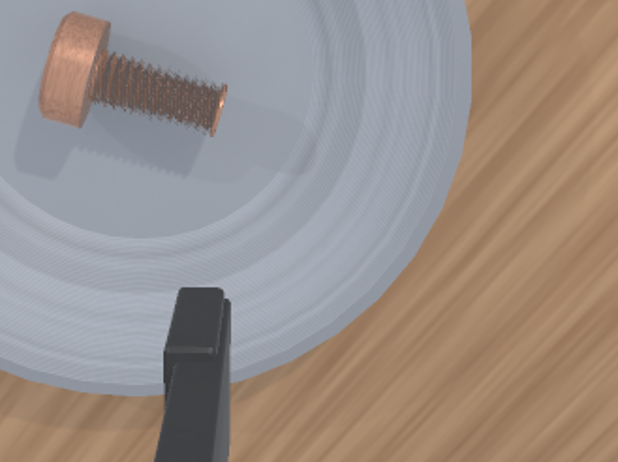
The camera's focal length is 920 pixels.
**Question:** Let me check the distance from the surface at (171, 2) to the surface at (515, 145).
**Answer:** 84 millimetres

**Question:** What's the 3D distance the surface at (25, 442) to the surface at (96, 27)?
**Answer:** 117 millimetres

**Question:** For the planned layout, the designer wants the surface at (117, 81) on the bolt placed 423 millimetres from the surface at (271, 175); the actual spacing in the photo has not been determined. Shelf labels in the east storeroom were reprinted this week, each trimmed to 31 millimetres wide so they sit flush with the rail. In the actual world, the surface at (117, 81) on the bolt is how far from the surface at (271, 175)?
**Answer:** 43 millimetres

